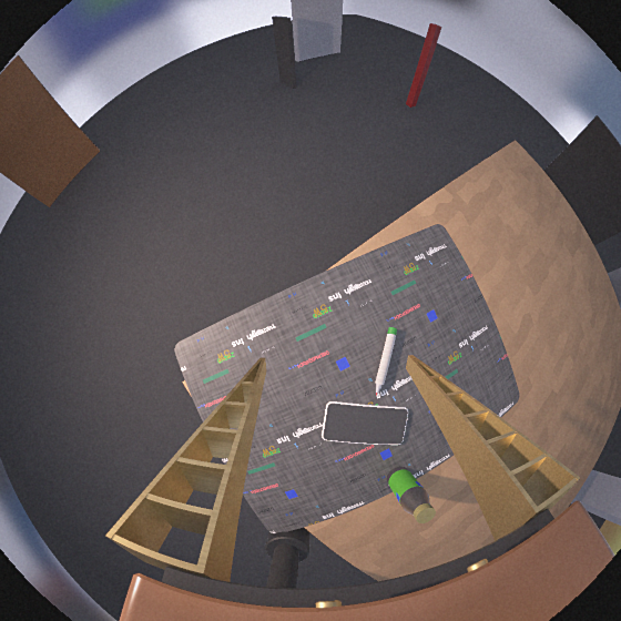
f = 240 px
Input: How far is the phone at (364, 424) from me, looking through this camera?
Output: About 14.8 inches
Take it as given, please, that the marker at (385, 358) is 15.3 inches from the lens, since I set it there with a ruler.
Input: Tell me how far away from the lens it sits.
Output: 15.3 inches
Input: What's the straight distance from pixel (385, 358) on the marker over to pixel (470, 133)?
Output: About 81.4 inches
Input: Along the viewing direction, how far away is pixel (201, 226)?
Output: About 44.4 inches
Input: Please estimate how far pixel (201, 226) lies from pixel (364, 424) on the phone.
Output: About 46.6 inches
